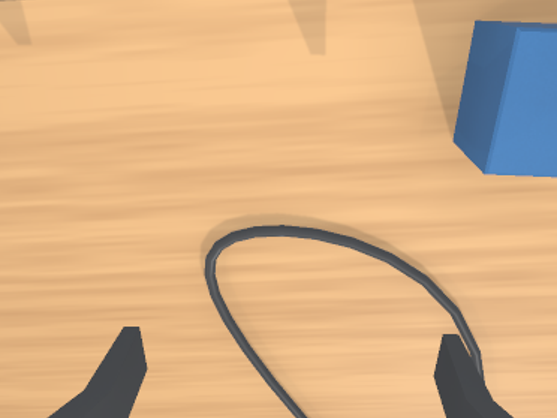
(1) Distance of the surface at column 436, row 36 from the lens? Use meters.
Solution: 0.162
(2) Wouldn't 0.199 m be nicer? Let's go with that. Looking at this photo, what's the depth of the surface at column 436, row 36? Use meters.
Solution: 0.162
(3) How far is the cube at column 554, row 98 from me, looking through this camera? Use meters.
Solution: 0.131
